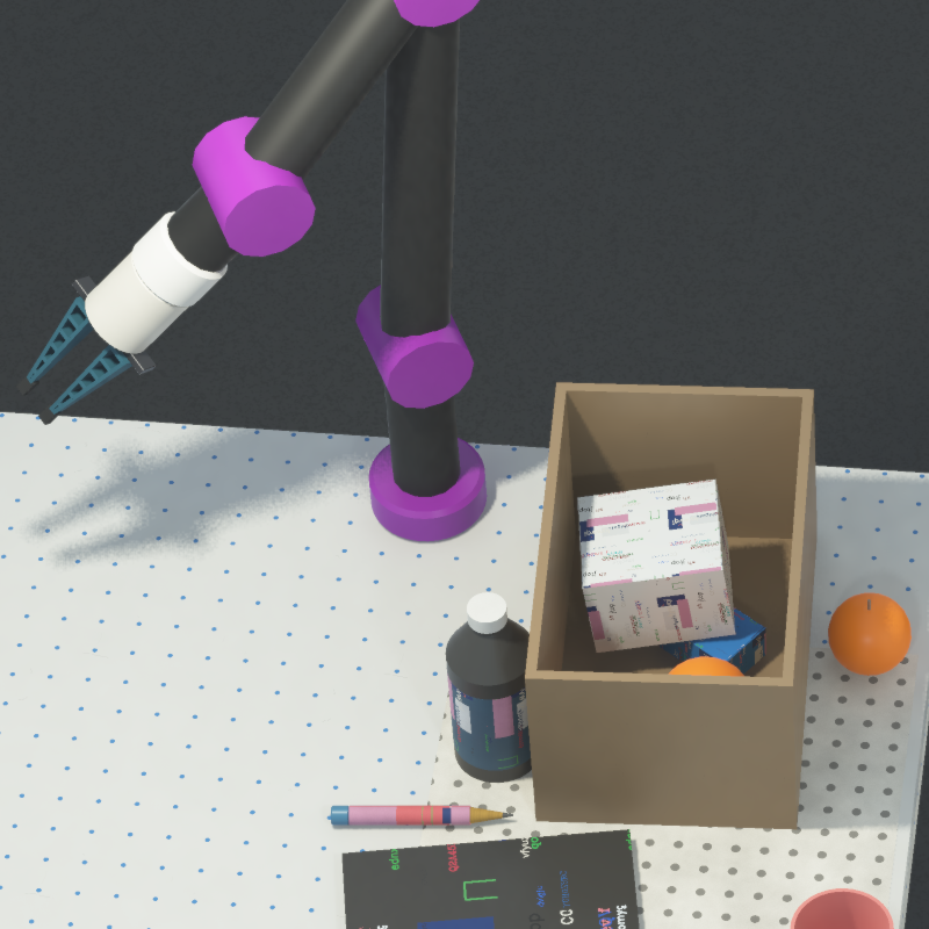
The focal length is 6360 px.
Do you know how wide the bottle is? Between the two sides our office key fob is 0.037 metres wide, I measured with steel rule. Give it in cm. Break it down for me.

Distance ~ 482.2 cm
Edge pixels: (449, 688), (524, 686)
Apparent size = sqrt((524 - 449)**2 + (688 - 686)**2) = 75 px
True size = distance * apparent size / focal length = 482.2 * 75 / 6360 = 5.7 cm
